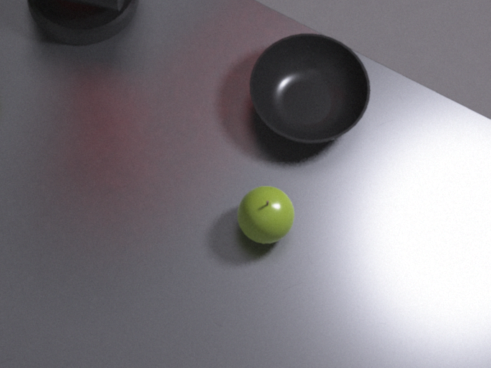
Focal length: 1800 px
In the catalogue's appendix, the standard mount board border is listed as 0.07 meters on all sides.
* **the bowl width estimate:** 0.13 meters
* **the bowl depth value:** 2.1 meters
